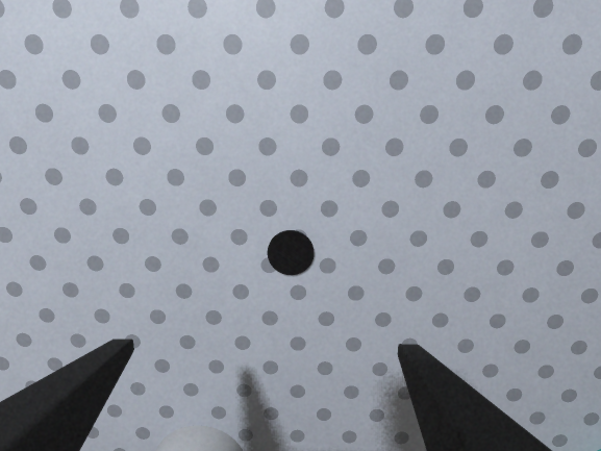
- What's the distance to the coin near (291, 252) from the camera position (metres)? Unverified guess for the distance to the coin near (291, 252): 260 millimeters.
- 0.207 m
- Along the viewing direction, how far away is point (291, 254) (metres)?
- 0.208 m
